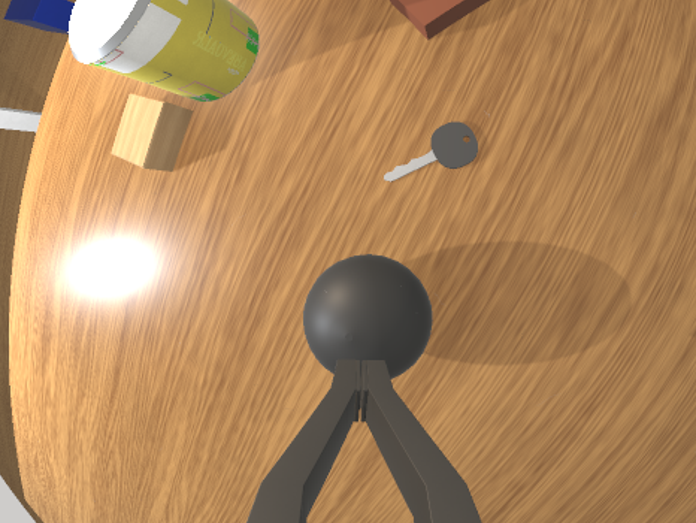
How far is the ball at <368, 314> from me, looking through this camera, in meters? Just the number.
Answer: 0.165
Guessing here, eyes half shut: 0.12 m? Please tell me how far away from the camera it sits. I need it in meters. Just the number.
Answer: 0.165
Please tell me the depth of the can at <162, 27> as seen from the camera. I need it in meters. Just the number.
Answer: 0.154
